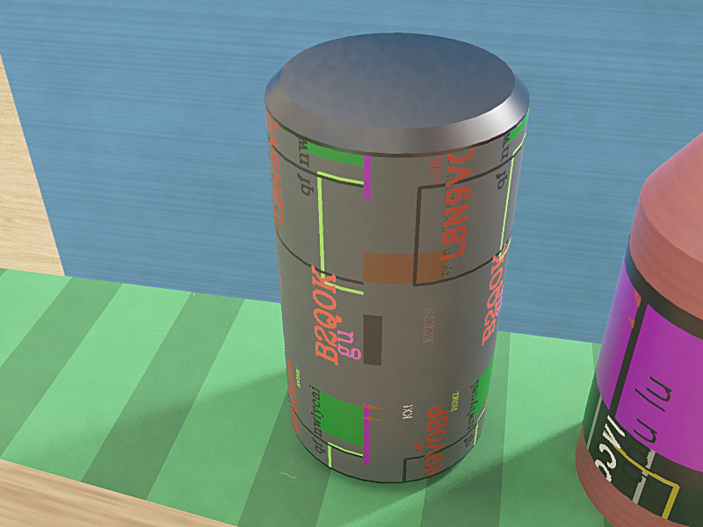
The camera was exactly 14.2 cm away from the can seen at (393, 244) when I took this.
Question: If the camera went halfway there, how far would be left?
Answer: That would be 7.1 cm.

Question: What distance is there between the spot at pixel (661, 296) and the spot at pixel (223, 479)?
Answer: It comes to 11.1 cm.

